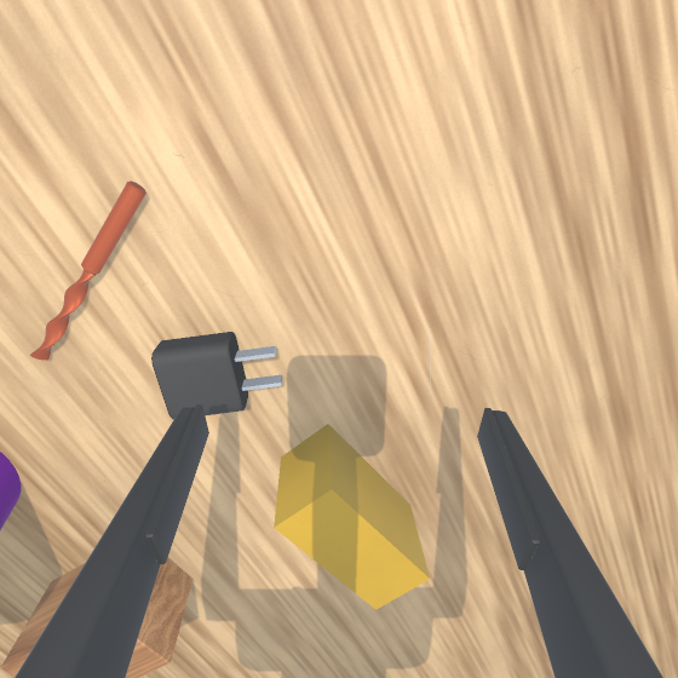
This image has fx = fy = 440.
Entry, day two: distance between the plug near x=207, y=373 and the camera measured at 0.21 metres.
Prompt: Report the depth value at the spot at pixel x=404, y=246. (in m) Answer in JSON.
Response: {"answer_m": 0.212}

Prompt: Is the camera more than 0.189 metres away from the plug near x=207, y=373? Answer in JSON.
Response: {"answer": true}

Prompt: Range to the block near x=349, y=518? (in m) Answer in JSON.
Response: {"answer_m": 0.212}

